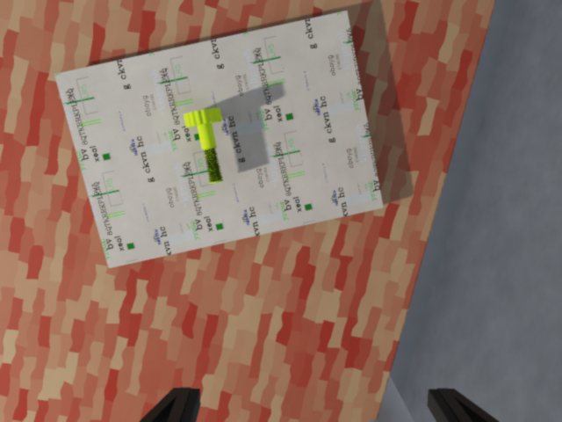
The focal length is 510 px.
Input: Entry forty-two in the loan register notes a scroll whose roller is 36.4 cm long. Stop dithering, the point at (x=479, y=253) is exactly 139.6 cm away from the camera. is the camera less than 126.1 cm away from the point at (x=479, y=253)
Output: no
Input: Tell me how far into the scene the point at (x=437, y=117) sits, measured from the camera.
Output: 59.3 cm
